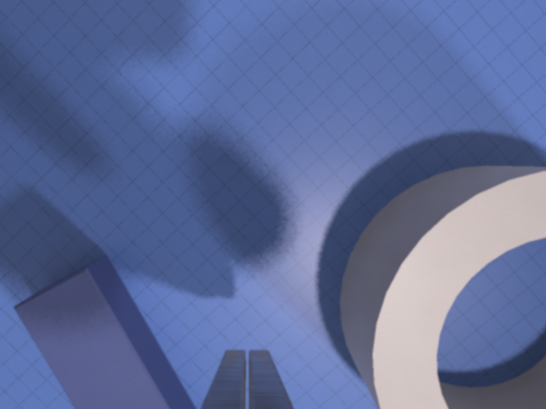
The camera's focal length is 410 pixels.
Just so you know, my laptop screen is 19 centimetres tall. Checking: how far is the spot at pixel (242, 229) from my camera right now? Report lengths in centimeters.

17.4 centimetres

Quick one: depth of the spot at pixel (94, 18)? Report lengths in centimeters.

16.1 centimetres

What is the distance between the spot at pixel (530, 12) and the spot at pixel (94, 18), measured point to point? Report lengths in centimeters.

17.1 centimetres

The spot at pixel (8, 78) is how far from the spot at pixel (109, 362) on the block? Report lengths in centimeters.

12.2 centimetres

